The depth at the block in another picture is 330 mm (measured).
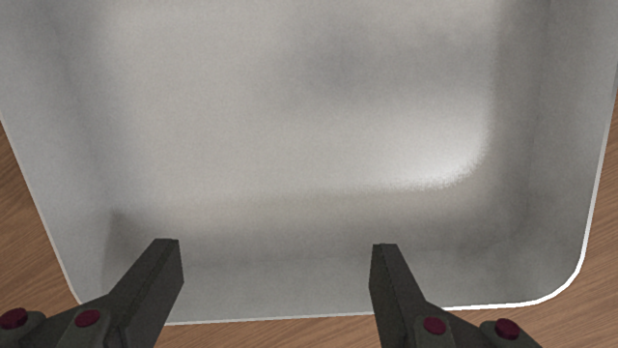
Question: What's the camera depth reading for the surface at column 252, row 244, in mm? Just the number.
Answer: 285

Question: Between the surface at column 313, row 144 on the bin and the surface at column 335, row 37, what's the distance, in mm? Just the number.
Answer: 70

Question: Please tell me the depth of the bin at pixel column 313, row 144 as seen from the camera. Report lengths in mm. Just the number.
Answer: 254

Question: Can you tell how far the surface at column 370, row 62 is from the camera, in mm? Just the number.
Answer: 233

